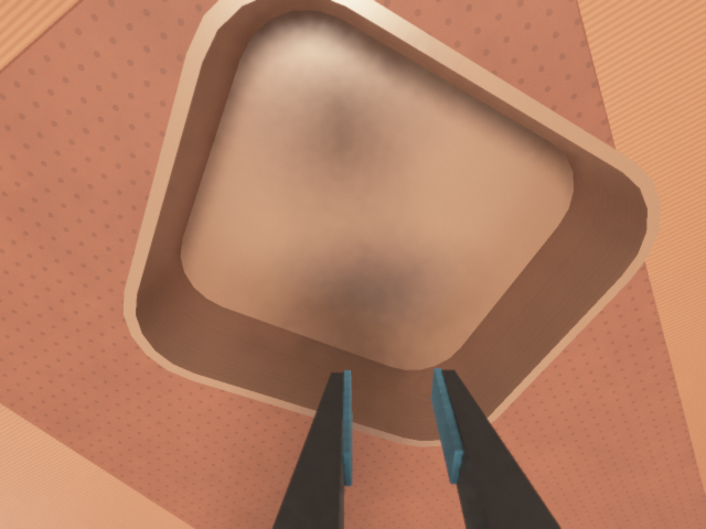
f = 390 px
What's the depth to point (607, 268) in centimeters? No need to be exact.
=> 21 cm
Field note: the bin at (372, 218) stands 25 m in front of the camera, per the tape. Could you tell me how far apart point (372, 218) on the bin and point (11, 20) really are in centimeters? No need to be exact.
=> 100 cm
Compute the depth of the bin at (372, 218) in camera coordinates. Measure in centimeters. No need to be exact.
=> Roughly 25 cm. The 25 m figure must have the wrong number or unit.
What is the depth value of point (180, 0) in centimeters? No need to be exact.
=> 19 cm
